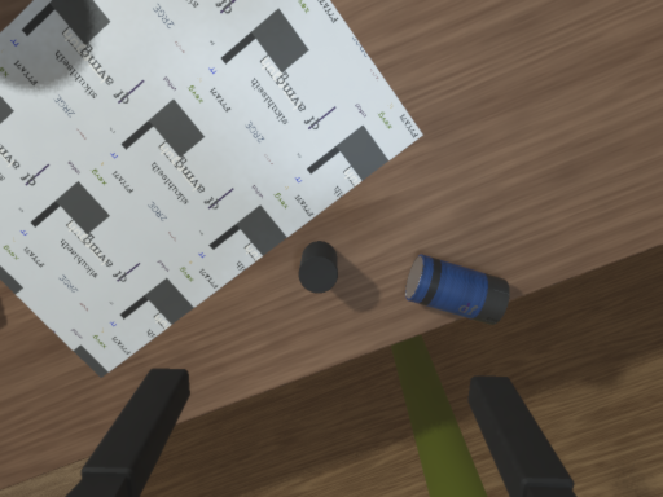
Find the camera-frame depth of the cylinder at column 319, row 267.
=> 29.5 centimetres
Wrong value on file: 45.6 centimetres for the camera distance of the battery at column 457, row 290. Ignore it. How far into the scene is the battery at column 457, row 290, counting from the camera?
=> 30.5 centimetres
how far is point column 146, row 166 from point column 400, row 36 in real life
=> 18.5 centimetres
